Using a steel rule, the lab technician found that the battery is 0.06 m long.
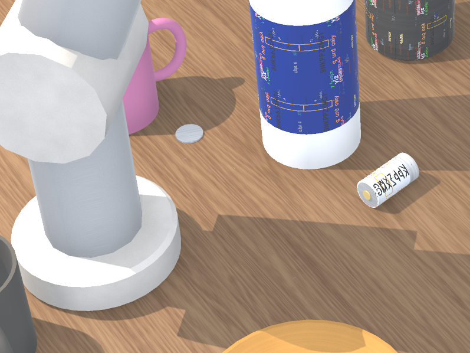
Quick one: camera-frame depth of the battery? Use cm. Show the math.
Real size = 6.0 cm (given)
Opposite edges: (361, 198), (414, 161)
Apparent size = sqrt((414 - 361)**2 + (198 - 161)**2) = 65 px
Focal length ~ 1490 px
Depth = focal length * real size / apparent size = 1490 * 6.0 / 65 = 137.5 cm
